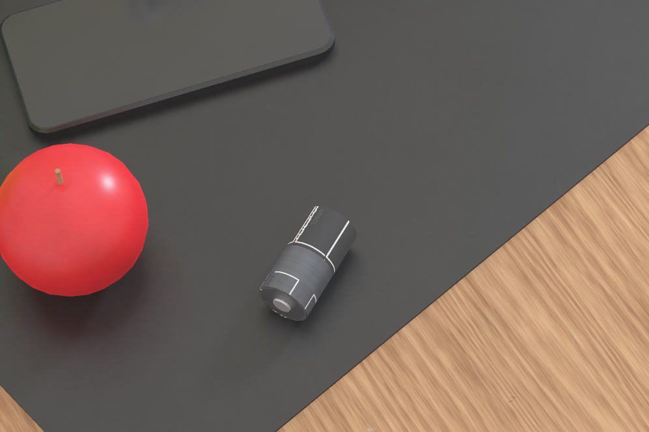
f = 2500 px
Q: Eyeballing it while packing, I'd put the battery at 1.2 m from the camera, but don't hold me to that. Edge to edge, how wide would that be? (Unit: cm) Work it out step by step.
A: Distance ≈ 117.9 cm
Endpoints: (285, 248), (330, 277)
Apparent span = √((330 - 285)² + (277 - 248)²) = 54 px
Real span = distance × apparent span / focal length = 117.9 × 54 / 2500 = 2.5 cm
